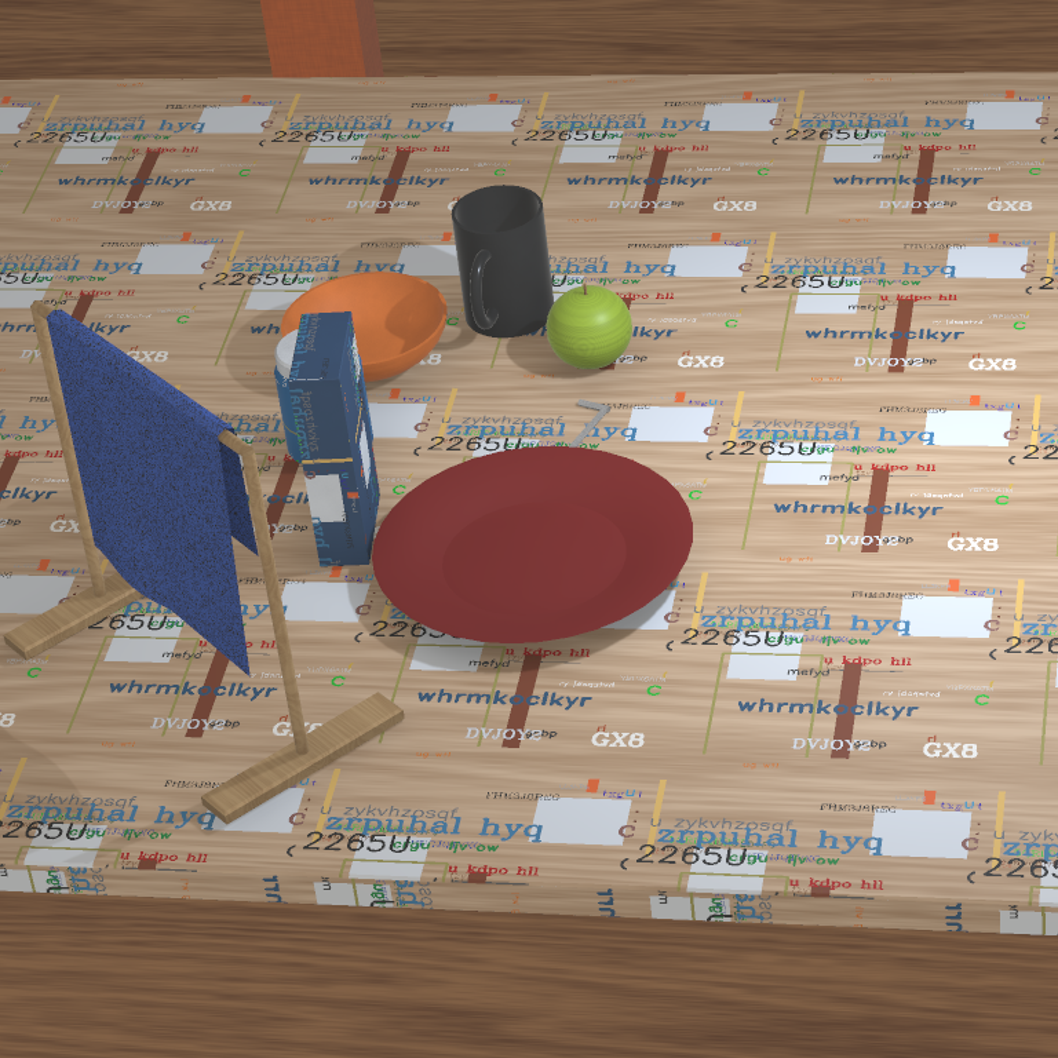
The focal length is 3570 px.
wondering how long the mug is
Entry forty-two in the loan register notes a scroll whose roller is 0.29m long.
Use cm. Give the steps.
Depth ≈ 296.5 cm
Opposite edges: (494, 187), (512, 336)
Span in the image = √((512 − 494)² + (336 − 187)²) = 150 px
Actual span = depth × span in the image / focal length = 296.5 × 150 / 3570 = 12.5 cm
